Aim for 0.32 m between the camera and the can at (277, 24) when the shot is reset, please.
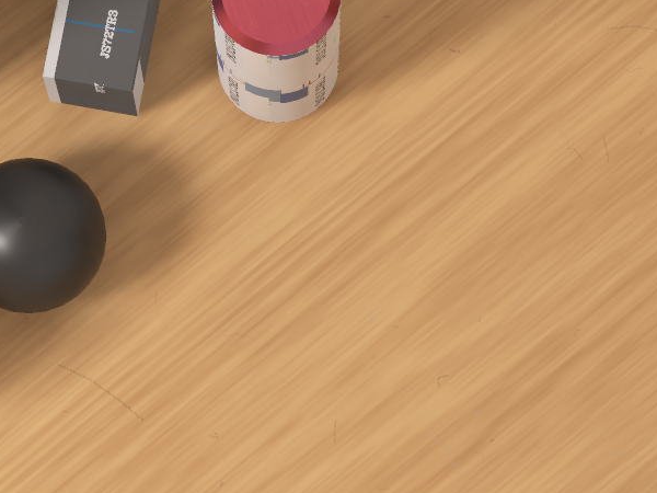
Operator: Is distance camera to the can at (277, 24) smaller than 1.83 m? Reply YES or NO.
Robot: YES.
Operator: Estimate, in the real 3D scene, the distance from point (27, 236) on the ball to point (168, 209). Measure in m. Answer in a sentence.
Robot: Going straight from point (27, 236) on the ball to point (168, 209) covers 0.09 m.
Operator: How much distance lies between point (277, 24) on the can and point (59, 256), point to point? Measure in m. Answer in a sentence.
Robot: The 3D distance between point (277, 24) on the can and point (59, 256) comes to 0.14 m.
